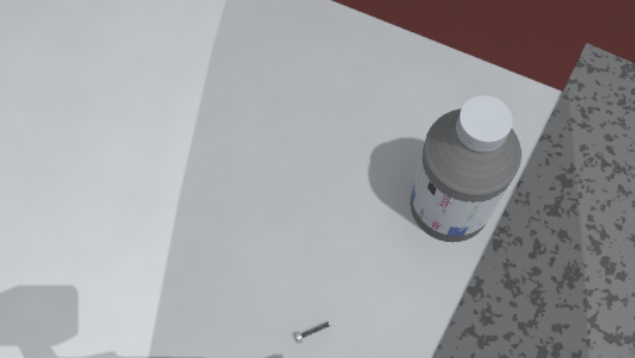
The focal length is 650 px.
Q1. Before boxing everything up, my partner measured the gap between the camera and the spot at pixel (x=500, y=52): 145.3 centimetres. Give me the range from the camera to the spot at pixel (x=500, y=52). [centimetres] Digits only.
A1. 145.3

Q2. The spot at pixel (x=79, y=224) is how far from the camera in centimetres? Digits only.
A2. 53.2

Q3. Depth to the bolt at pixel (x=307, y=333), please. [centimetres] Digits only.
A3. 48.5

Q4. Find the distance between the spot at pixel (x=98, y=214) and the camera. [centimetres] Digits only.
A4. 53.5

